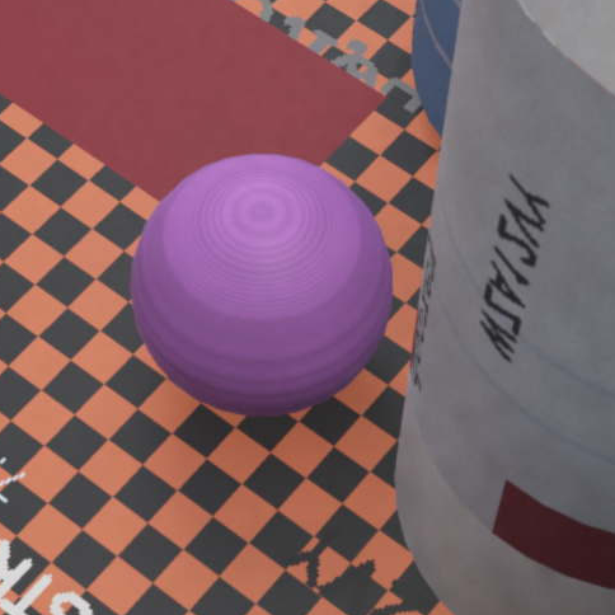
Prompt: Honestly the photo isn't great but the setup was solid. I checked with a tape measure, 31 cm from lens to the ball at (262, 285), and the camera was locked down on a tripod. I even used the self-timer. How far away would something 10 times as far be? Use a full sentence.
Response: That comes to 310 cm.

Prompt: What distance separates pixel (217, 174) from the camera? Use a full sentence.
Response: The range from the camera to pixel (217, 174) is 32.2 cm.

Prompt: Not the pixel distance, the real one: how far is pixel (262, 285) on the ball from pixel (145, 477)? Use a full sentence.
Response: A string stretched from pixel (262, 285) on the ball to pixel (145, 477) would measure 5.1 cm.

